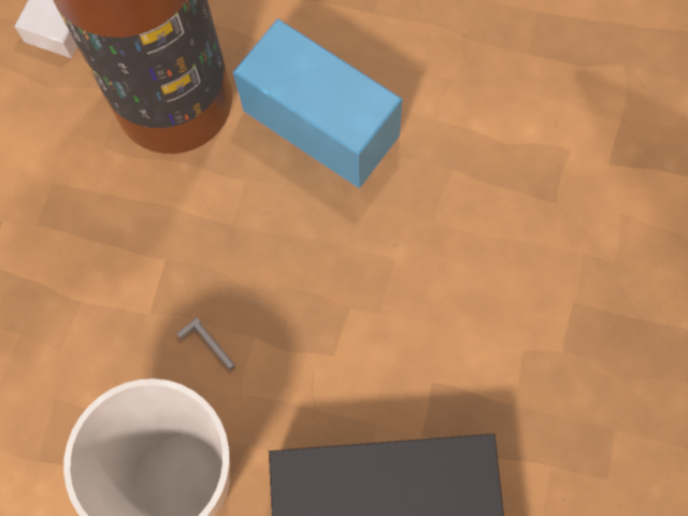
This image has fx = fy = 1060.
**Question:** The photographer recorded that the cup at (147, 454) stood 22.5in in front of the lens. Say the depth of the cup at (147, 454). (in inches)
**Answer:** 22.5in, as you mentioned.

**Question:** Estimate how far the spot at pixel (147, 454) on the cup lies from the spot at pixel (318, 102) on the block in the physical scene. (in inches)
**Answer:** Straight line: 8.3in.

